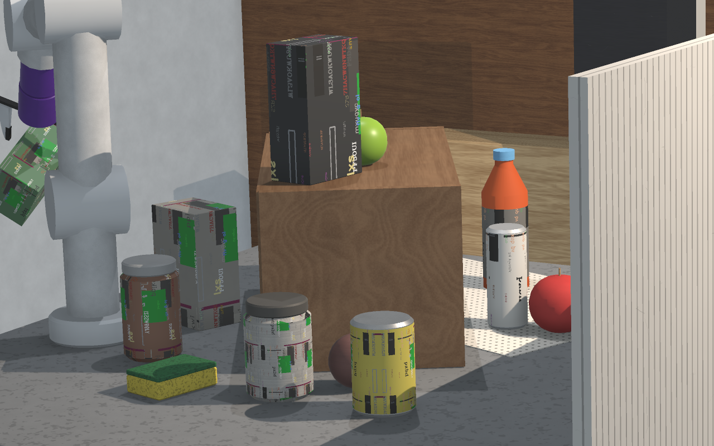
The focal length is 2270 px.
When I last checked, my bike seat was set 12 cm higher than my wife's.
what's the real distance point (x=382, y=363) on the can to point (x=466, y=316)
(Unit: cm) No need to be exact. About 48 cm
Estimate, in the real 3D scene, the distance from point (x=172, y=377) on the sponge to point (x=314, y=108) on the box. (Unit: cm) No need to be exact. About 37 cm
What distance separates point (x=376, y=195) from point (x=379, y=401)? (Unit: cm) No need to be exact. About 29 cm
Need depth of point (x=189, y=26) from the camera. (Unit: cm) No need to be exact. About 635 cm
